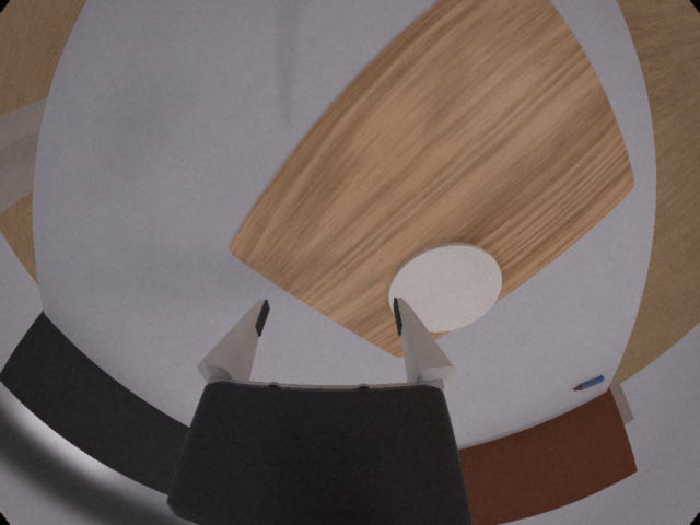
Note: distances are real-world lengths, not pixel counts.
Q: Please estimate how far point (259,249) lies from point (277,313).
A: Roughly 0.075 m.
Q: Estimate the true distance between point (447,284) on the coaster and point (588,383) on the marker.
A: Roughly 0.445 m.
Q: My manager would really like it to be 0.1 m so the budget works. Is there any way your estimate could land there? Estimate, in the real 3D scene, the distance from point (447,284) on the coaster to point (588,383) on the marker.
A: Roughly 0.445 m.
